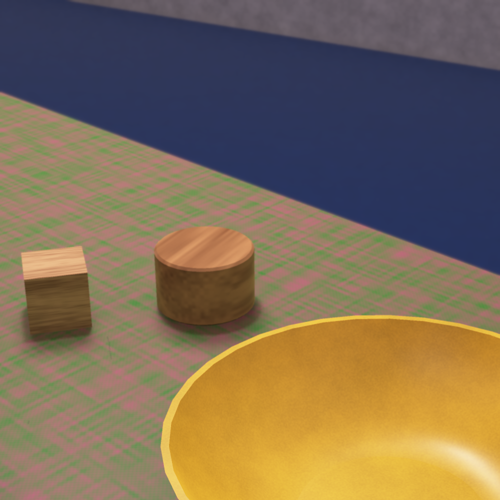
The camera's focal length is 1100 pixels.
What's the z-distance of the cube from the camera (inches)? 21.5 inches.
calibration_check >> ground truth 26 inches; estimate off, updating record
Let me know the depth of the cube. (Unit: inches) 26 inches.
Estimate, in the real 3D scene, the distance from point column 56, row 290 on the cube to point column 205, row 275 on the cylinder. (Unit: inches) 3.5 inches.
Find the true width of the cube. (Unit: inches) 1.5 inches.
